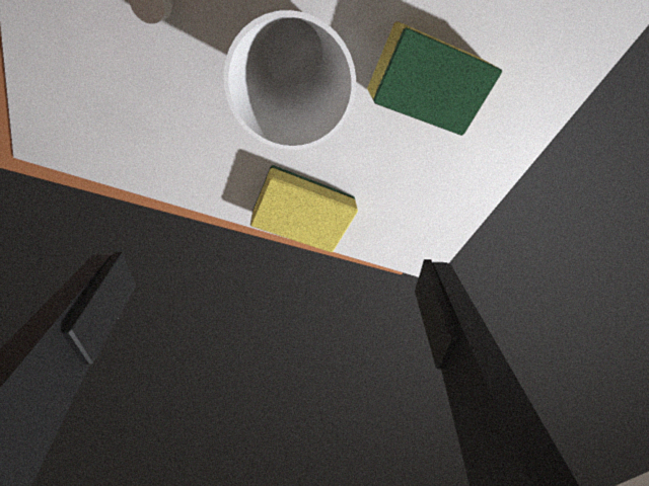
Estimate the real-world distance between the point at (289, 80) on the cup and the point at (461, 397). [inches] 12.4
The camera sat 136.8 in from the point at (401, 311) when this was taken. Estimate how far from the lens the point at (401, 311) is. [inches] 136.8
